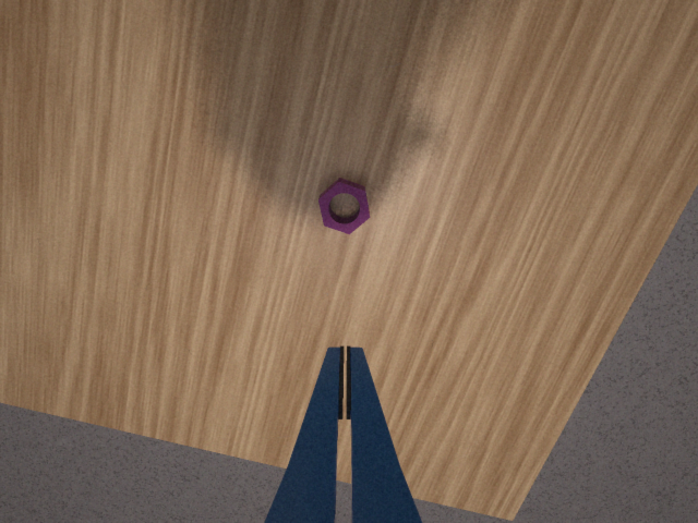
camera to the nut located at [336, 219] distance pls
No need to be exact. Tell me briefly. 0.25 m or so.
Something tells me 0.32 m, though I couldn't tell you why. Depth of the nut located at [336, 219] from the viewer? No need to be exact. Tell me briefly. About 0.25 m from the camera.
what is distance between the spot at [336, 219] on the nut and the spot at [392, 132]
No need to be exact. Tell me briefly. My estimate is 0.06 m.
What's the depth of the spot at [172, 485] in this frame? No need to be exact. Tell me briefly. Maybe 1.54 m.
